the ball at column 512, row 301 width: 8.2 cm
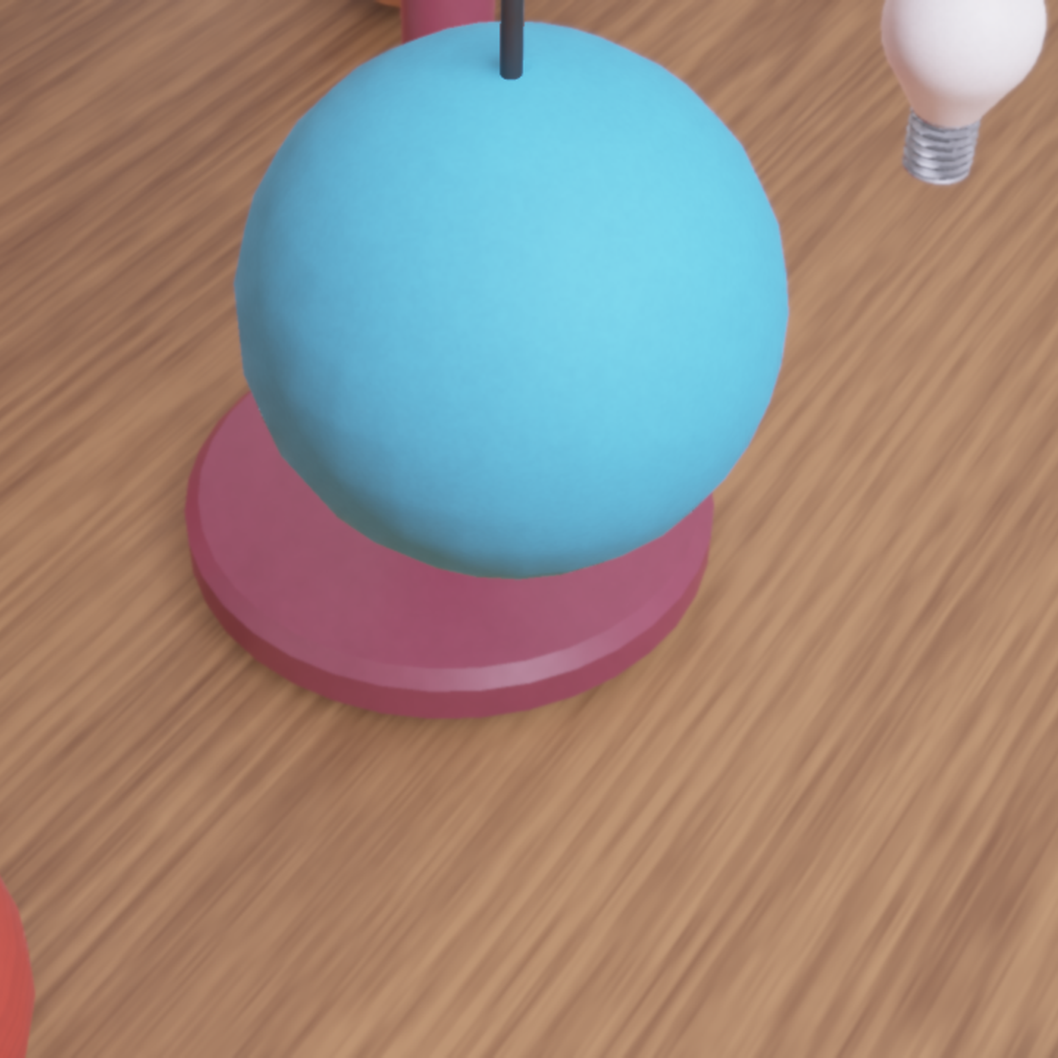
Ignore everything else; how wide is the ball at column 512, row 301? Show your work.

Physical size ~ 8.2 cm (as stated)
Answer: 8.2 cm
